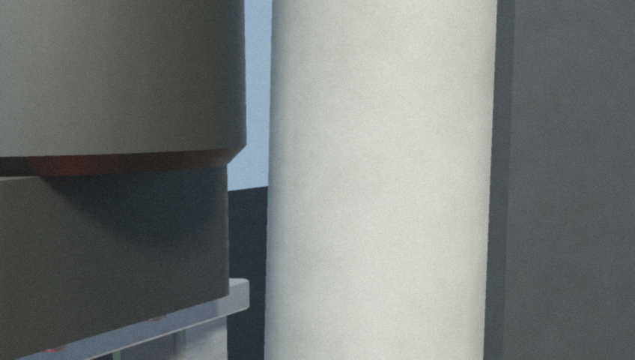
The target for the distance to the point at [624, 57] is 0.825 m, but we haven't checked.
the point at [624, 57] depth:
2.196 m
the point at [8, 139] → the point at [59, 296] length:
0.025 m
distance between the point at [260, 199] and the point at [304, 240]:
5.229 m
